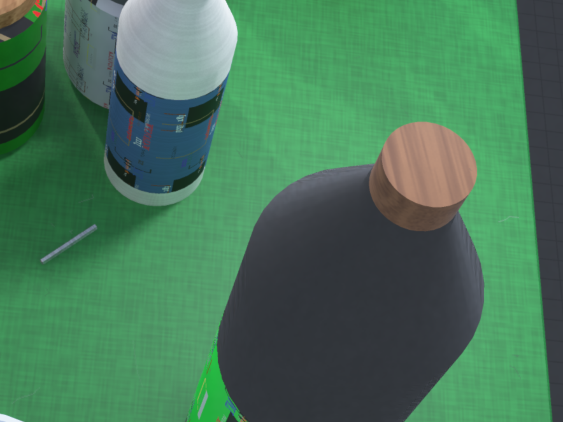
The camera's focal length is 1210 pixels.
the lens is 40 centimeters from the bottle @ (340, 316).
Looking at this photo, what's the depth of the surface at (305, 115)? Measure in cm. 74.3 centimeters
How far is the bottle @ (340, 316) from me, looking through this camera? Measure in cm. 40 centimeters
